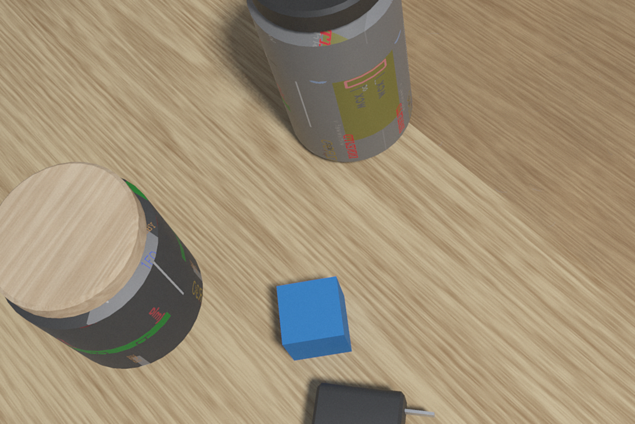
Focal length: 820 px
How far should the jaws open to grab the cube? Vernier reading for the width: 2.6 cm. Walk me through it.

Real size = 2.6 cm (as stated)
So the width is 2.6 cm.
